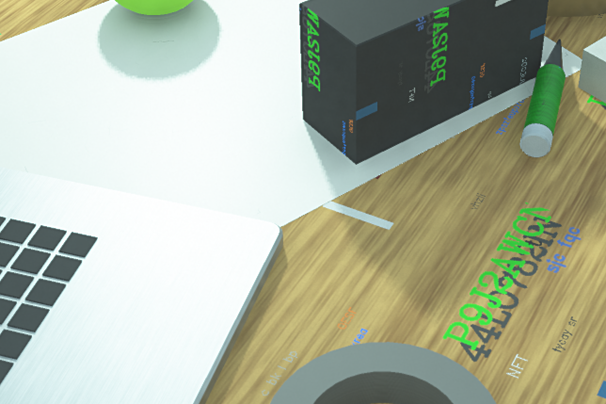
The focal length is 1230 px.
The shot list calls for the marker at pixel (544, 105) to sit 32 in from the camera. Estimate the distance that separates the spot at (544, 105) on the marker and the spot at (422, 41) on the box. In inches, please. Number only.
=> 3.8
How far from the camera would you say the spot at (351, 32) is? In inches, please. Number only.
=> 27.8
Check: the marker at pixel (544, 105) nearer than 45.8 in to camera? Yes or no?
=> Yes.
